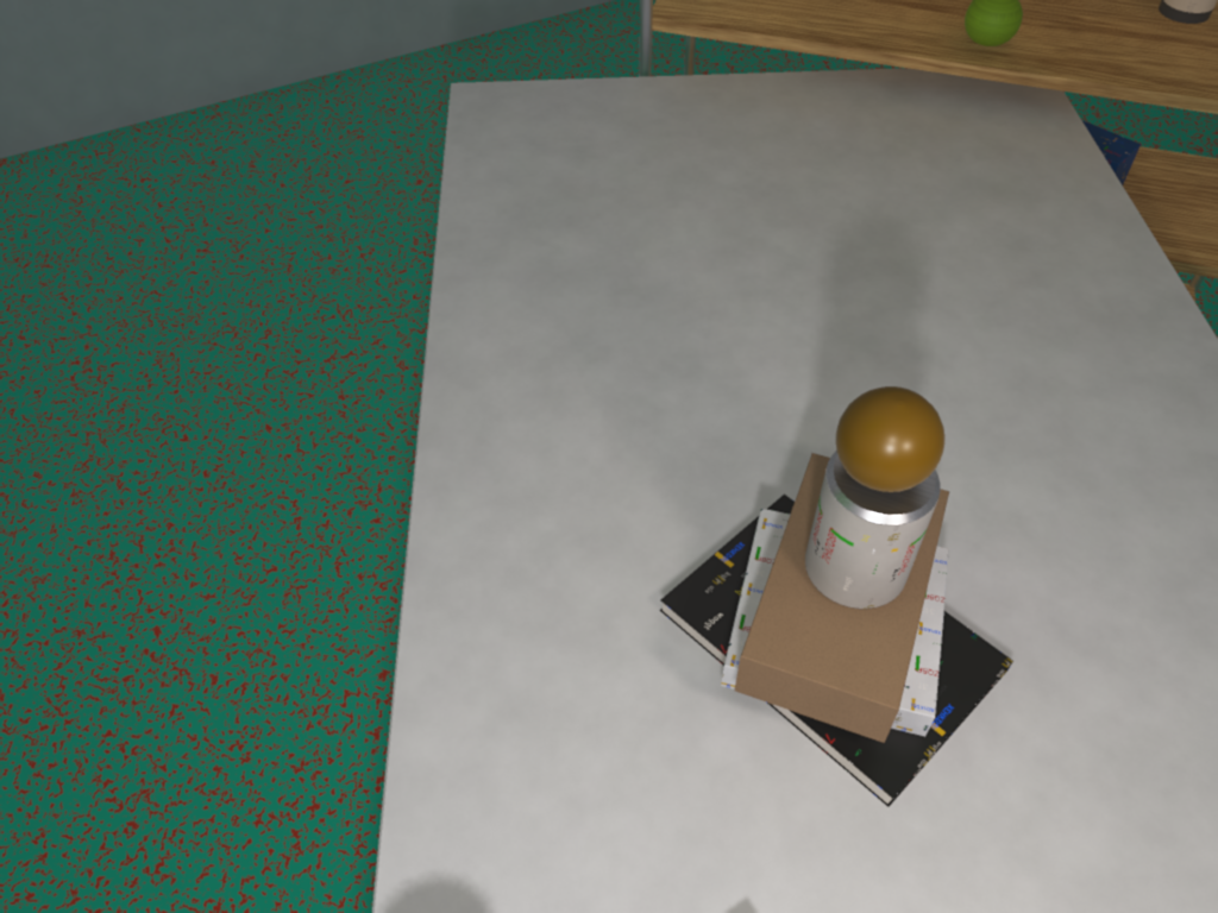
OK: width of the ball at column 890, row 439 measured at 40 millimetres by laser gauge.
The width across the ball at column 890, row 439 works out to 40 millimetres.
